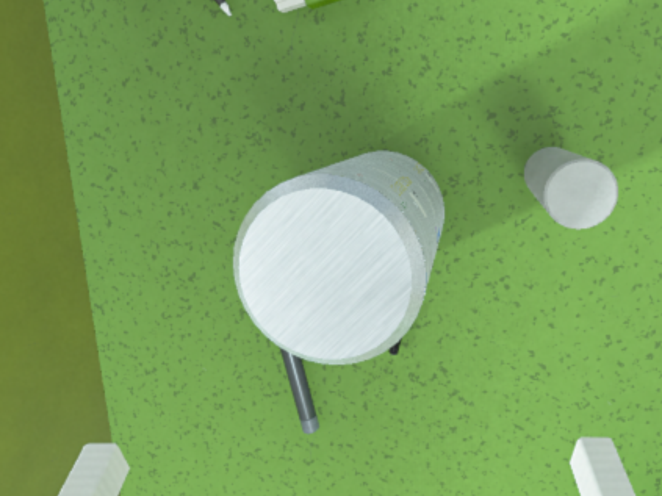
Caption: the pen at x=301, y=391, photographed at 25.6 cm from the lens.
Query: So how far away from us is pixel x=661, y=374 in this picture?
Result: 21.5 cm.
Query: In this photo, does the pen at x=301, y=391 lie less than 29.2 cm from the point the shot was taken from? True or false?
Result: True.
